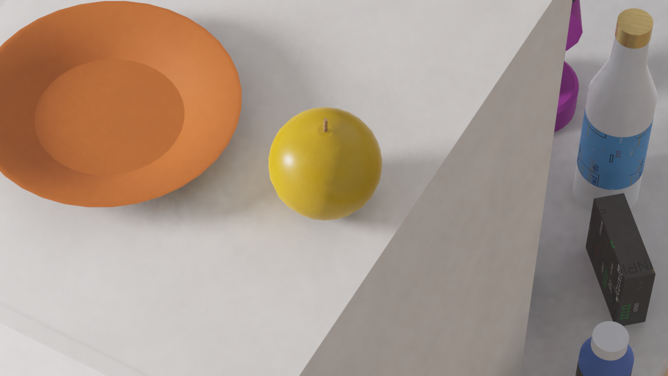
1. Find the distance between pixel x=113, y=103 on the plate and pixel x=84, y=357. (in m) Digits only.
0.19
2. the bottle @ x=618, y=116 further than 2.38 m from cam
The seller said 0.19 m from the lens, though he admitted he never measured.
nope
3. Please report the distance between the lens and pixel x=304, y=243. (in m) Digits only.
1.26
